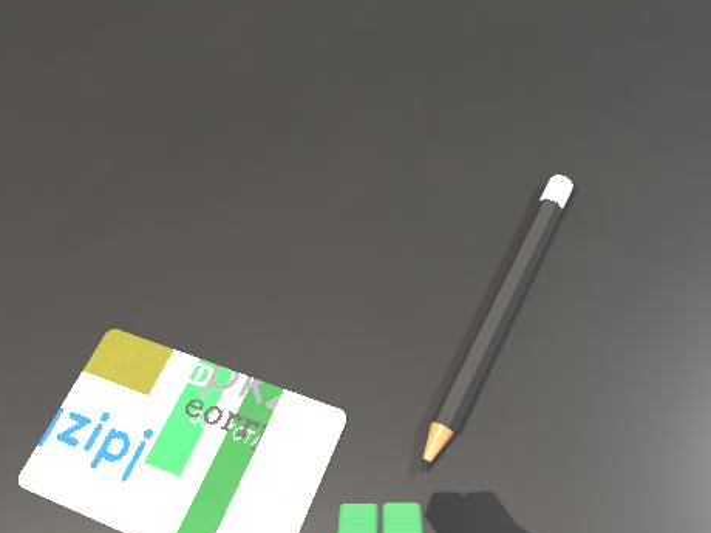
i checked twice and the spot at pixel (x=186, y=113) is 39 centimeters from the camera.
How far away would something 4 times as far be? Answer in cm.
156
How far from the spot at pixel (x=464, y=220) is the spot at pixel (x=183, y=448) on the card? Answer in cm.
15.4
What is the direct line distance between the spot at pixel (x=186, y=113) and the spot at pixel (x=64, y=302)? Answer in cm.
11.4
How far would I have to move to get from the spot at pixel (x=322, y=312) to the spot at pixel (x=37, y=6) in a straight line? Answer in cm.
27.3
